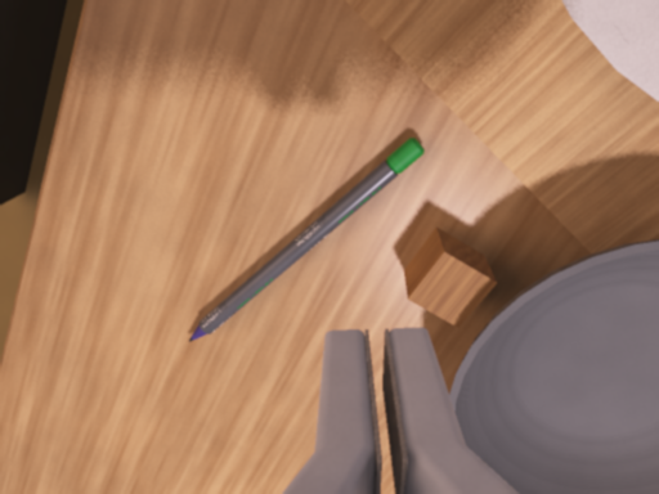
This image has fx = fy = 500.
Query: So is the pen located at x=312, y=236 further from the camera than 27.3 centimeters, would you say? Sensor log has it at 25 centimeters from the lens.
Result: no
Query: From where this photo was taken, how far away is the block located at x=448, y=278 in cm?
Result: 23.3 centimeters
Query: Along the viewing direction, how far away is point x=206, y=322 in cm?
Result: 27.7 centimeters
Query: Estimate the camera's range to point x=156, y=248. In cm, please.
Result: 27 centimeters
